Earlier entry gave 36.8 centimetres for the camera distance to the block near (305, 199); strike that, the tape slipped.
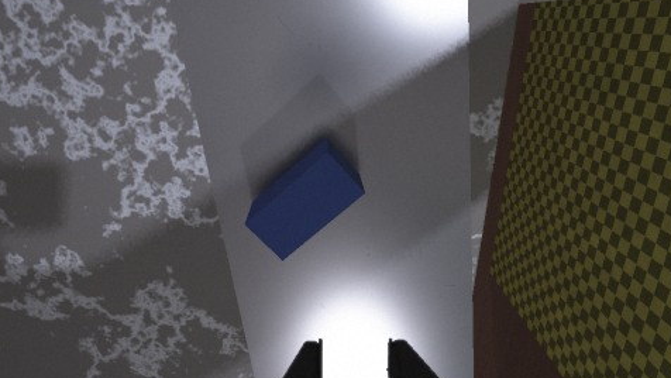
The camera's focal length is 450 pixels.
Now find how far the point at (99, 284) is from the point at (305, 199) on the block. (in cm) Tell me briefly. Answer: Just about 24.6 centimetres.
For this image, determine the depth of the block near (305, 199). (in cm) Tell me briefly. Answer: 38.2 centimetres, roughly.
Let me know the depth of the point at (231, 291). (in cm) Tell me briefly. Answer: 46.9 centimetres.
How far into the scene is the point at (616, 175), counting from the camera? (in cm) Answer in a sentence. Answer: It's about 76.3 centimetres away.
